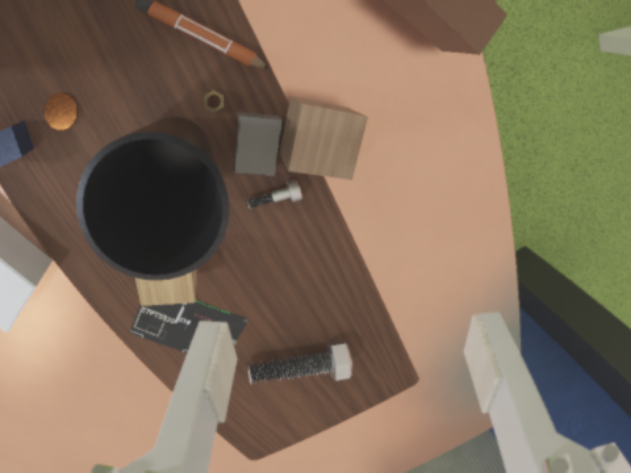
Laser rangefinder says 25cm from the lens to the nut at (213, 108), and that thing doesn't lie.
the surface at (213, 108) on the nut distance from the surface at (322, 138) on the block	7.4cm
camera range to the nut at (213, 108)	25cm
